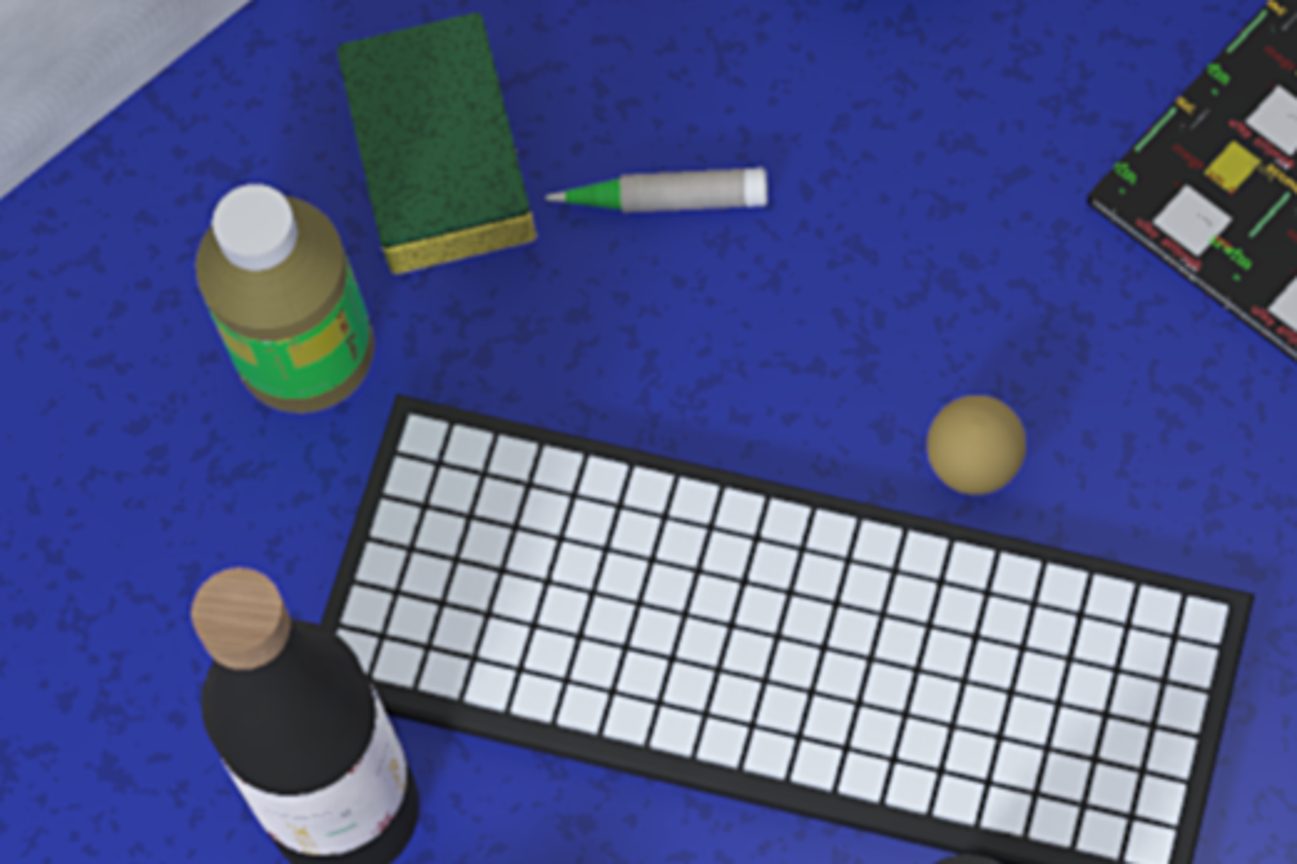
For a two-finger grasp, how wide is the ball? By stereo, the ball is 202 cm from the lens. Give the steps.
Distance from the camera = 202.0 cm (from the question)
Opposite edges: (929, 445), (1024, 445)
Size in the image = 1024 - 929 = 95 px
Focal length ≈ 3650 px
Real size = distance from the camera · size in the image / focal length = 202.0 · 95 / 3650 = 5.3 cm
